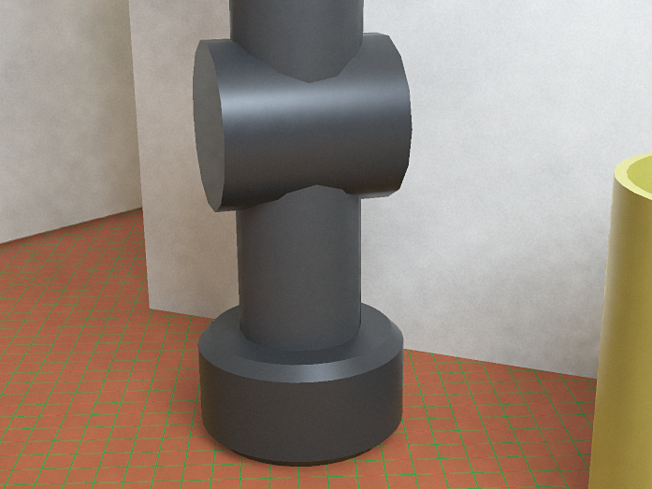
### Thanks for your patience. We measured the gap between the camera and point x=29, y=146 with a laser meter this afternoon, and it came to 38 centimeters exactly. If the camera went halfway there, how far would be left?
19 centimeters

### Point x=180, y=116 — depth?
about 29.4 centimeters

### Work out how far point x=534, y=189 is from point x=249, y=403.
about 9.5 centimeters

